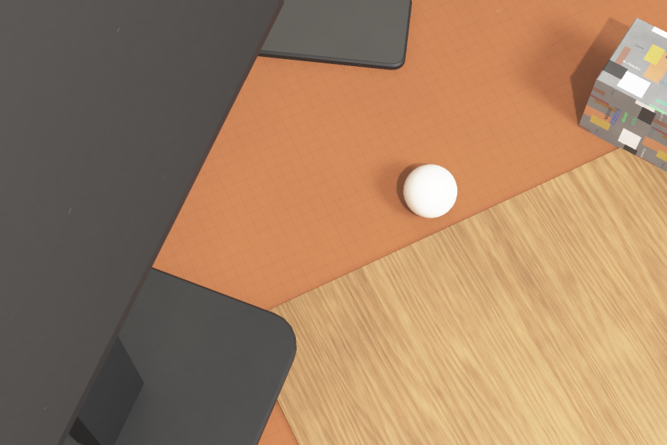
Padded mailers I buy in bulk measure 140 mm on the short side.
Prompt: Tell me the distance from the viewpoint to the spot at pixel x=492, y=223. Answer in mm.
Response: 853

